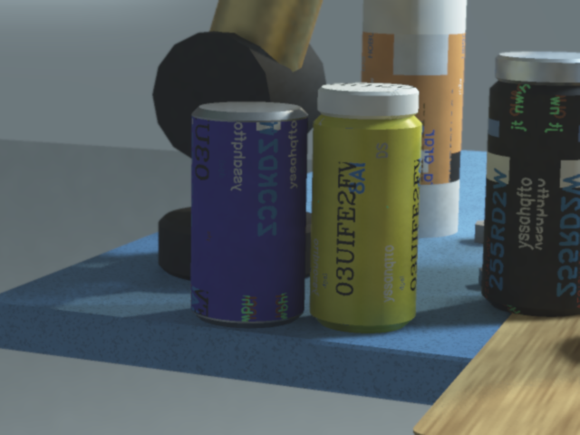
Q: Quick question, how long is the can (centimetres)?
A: 12.8
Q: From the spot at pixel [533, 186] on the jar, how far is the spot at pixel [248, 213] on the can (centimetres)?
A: 16.5
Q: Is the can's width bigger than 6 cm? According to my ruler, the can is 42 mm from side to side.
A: No
